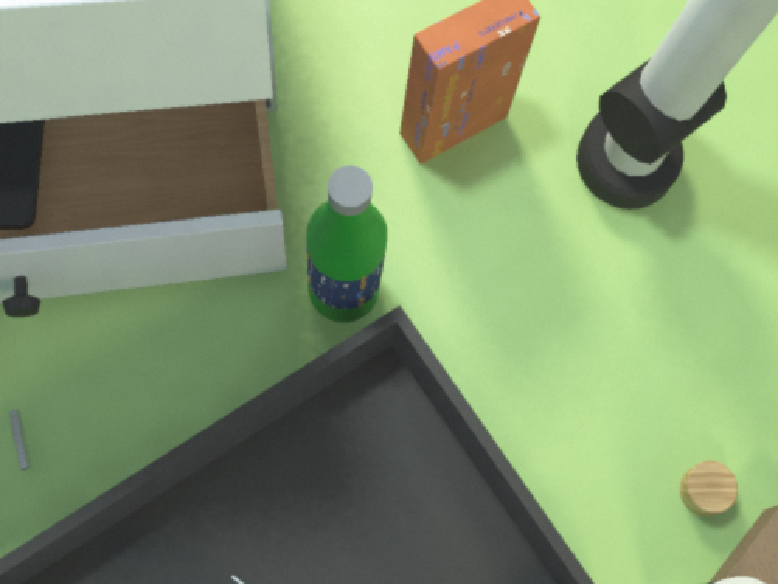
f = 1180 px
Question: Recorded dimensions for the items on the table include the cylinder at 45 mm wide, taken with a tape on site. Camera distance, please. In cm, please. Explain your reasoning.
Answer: Real size = 4.5 cm (given)
Opposite edges: (680, 489), (736, 489)
Size in pixels = 736 - 680 = 56 px
Depth = focal length * real size / size in pixels = 1180 * 4.5 / 56 = 94.8 cm
